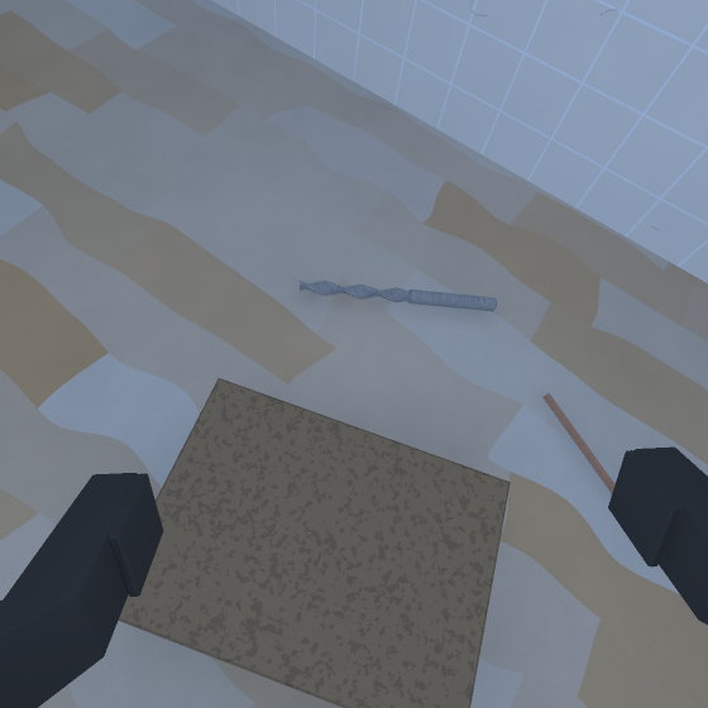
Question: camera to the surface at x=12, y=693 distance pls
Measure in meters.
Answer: 0.066 m

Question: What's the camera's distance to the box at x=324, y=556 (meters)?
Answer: 0.135 m

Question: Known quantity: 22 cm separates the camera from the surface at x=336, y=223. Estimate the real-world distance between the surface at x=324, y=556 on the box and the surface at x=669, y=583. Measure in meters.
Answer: 0.122 m

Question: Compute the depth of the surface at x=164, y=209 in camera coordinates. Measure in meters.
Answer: 0.213 m

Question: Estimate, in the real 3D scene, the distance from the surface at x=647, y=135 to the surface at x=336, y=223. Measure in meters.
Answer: 0.188 m

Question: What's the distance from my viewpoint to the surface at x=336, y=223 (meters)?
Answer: 0.22 m

